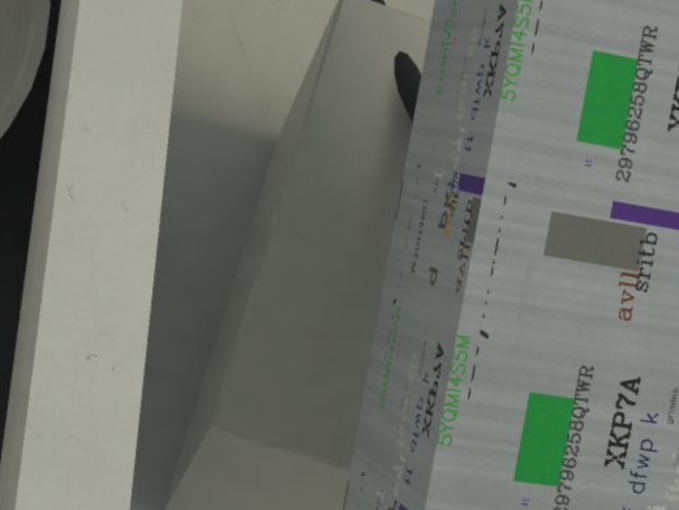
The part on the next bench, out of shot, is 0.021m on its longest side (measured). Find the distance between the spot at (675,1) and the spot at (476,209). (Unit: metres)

0.042

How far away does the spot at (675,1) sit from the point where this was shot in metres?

0.272

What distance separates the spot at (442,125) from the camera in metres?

0.29

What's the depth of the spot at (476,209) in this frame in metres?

0.269

